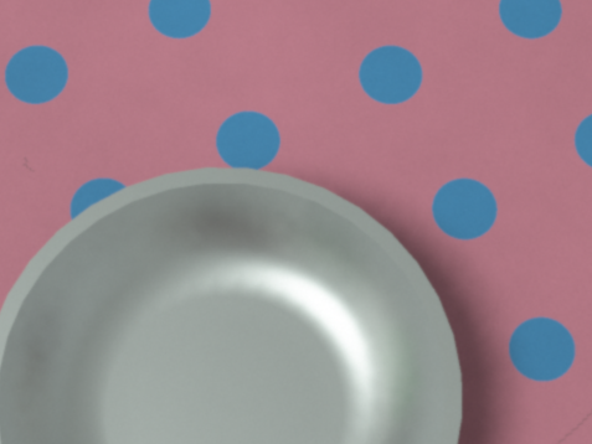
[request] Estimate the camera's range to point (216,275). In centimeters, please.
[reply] 35.9 centimeters.
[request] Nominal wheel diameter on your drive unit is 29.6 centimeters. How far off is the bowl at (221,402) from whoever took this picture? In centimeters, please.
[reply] 35.2 centimeters.
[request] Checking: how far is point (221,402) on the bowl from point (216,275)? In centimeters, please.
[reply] 2.4 centimeters.
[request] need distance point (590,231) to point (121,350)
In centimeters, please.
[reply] 9 centimeters.
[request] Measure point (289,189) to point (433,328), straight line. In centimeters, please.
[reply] 3.6 centimeters.
